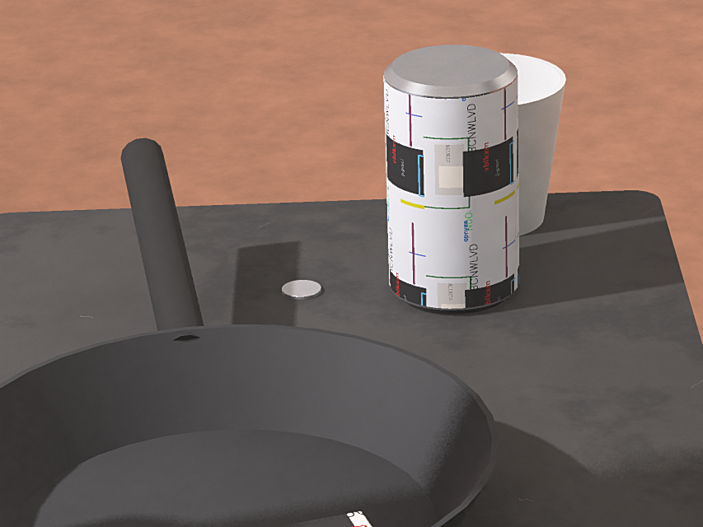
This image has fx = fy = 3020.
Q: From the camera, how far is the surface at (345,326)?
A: 1.5 metres
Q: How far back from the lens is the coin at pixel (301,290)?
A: 1.54 metres
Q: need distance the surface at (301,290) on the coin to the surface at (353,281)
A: 0.03 metres
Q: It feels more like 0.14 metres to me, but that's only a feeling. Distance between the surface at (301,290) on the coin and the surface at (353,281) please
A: 0.03 metres
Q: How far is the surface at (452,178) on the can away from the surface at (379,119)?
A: 2.47 metres
